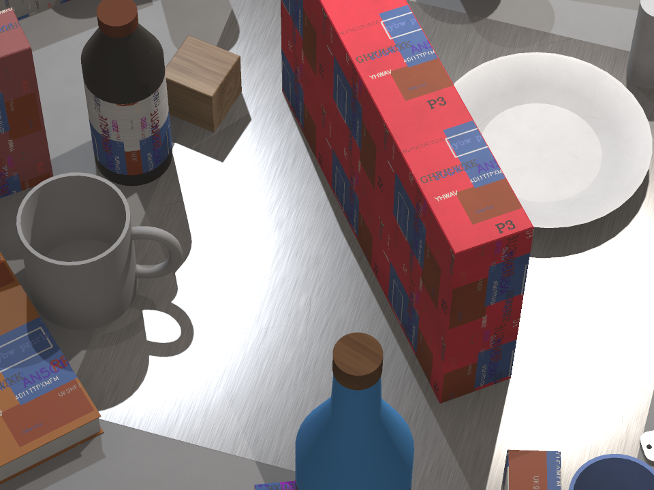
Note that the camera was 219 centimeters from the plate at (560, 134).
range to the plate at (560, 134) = 219 centimeters
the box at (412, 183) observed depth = 186 centimeters
